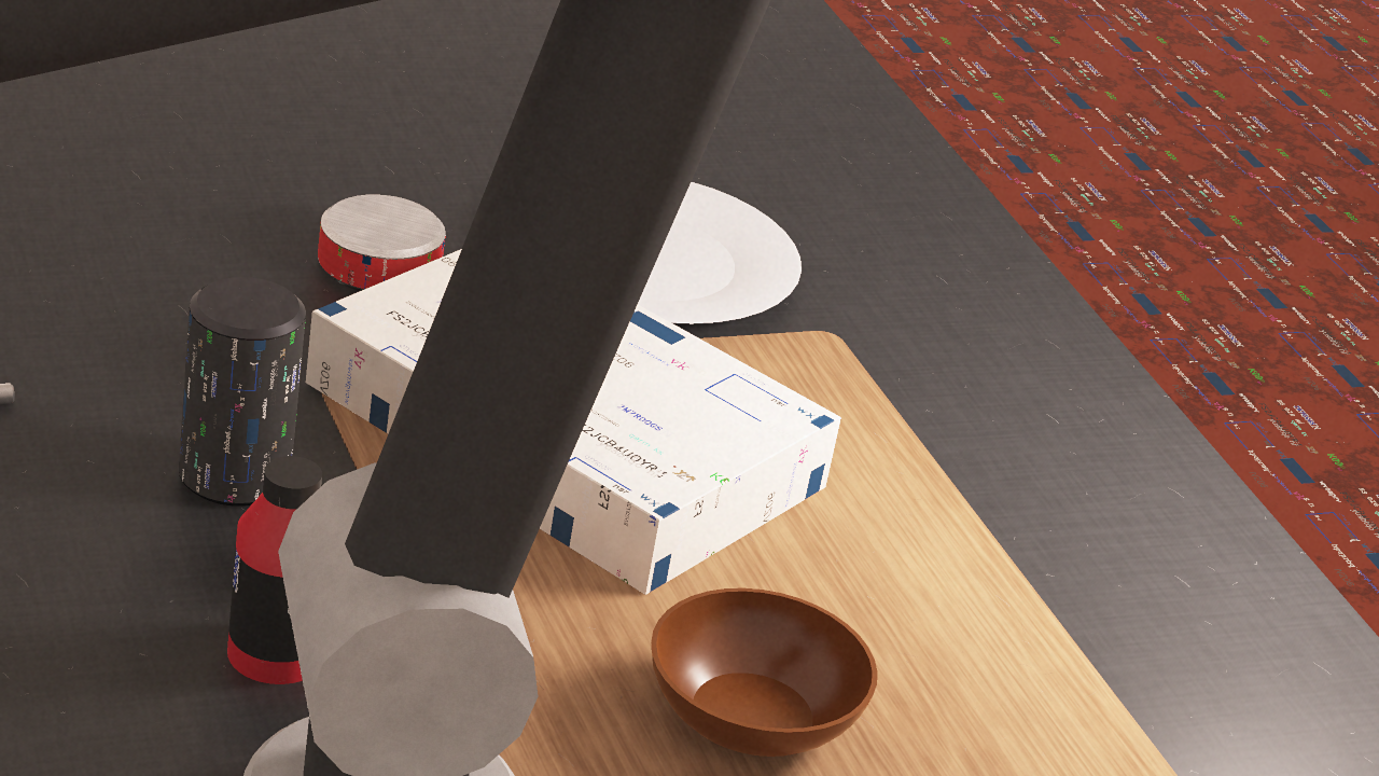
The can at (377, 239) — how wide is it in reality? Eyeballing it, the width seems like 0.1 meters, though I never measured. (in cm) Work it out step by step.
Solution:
Distance ≈ 178.0 cm
Opposite edges: (318, 259), (431, 212)
Size in pixels = sqrt((431 - 318)^2 + (259 - 212)^2) = 122 px
Focal length ≈ 2610 px
Actual size = distance * size in pixels / focal length = 178.0 * 122 / 2610 = 8.3 cm
